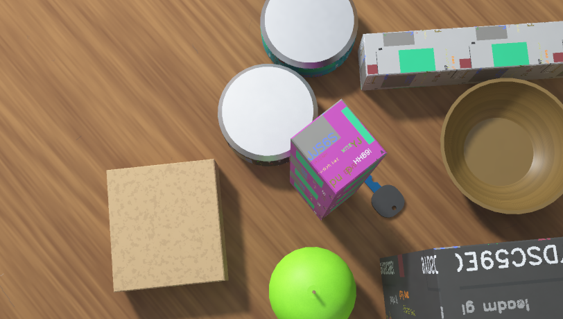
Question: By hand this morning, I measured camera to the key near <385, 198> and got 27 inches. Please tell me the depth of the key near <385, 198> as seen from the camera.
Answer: 27 inches

